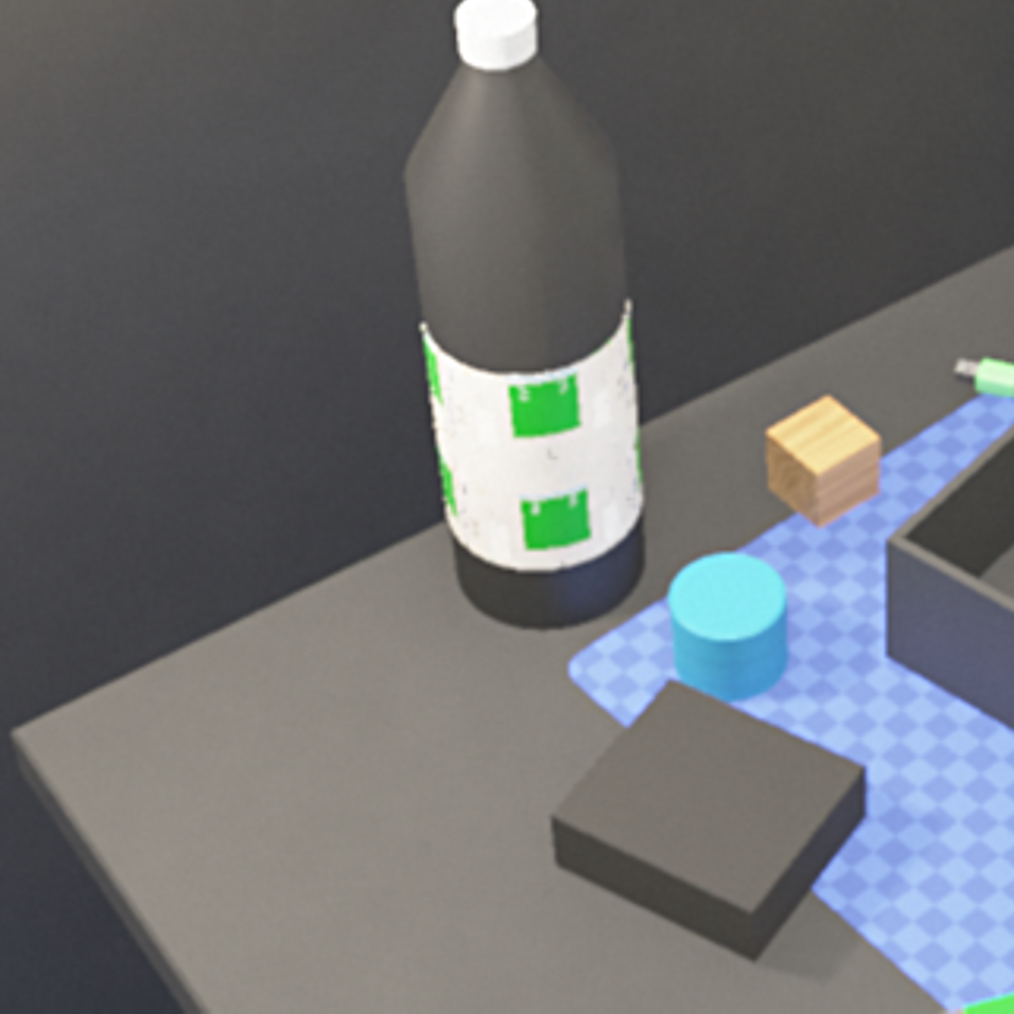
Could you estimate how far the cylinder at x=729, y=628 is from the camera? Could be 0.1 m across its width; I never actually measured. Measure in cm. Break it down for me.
Actual size ≈ 4.9 cm
Edges: (672, 628), (785, 628)
Size in the image = 785 - 672 = 113 px
Focal length ≈ 3150 px
Depth = focal length × actual size / size in the image = 3150 × 4.9 / 113 = 136.6 cm
